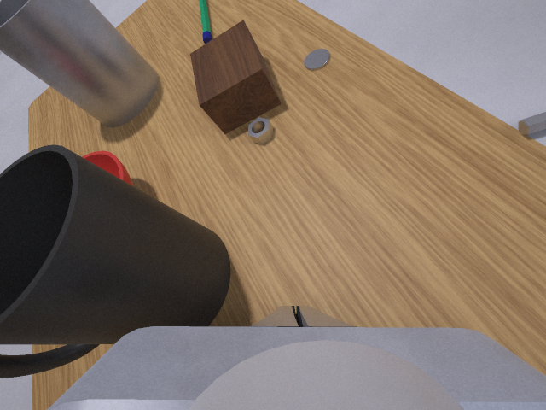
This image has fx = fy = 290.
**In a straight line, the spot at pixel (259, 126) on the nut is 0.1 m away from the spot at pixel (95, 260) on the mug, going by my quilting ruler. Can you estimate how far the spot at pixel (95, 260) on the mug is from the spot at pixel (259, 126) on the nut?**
0.1 m

